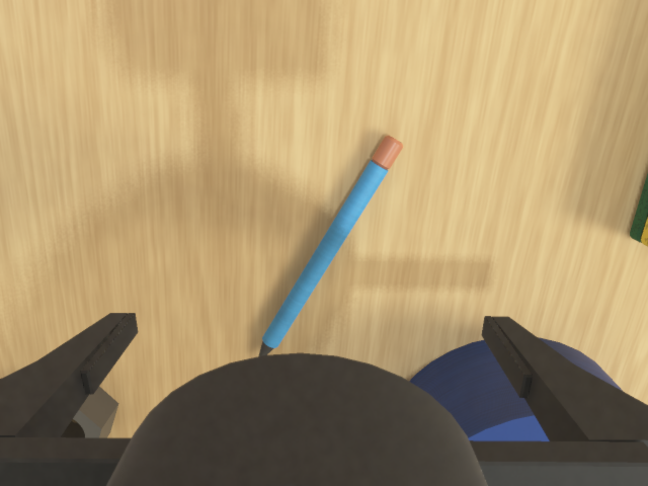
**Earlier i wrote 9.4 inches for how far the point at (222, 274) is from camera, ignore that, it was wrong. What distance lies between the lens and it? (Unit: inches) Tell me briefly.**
The range from the camera to the point at (222, 274) is 7.4 inches.

